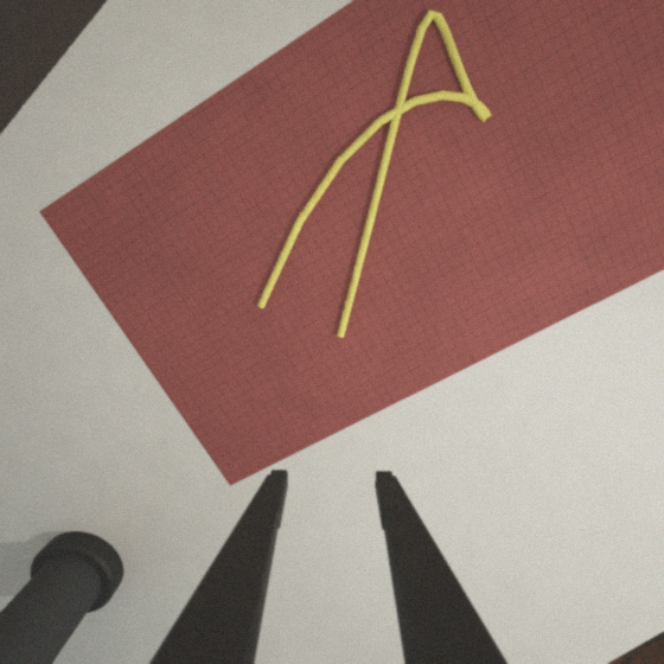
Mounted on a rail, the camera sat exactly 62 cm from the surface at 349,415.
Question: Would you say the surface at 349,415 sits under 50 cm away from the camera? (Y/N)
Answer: N

